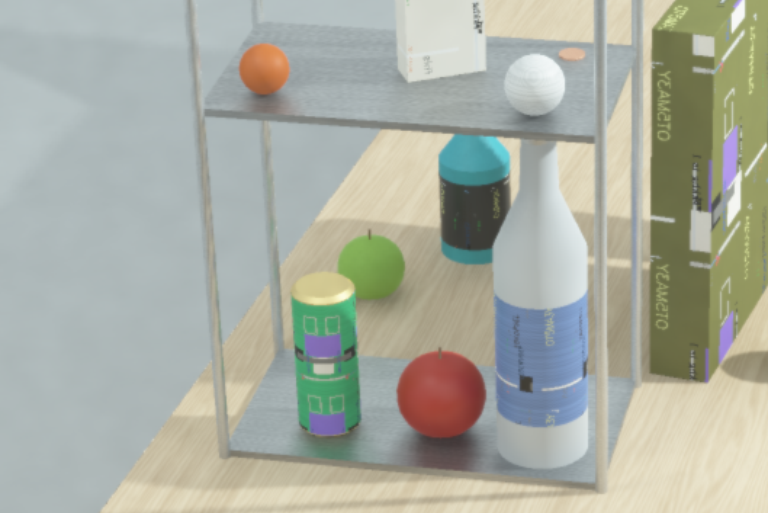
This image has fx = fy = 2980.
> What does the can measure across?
Approximately 0.05 m.
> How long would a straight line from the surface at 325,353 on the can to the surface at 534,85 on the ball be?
Approximately 0.32 m.
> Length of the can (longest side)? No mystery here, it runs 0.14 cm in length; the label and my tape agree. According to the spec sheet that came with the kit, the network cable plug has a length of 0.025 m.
0.14 cm can't be right. It looks like about 0.14 m.
